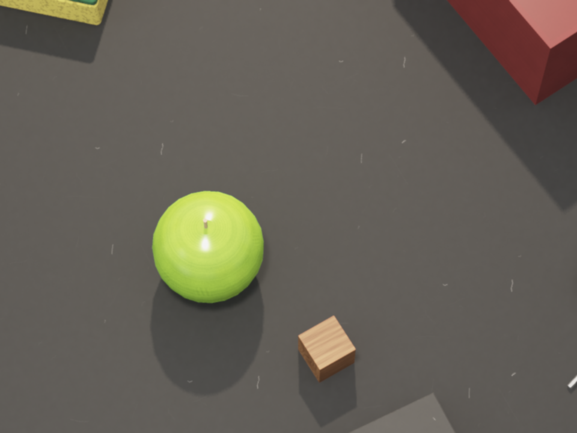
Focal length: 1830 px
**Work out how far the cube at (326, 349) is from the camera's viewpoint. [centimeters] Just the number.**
113.1

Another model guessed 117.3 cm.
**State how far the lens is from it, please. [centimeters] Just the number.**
113.1

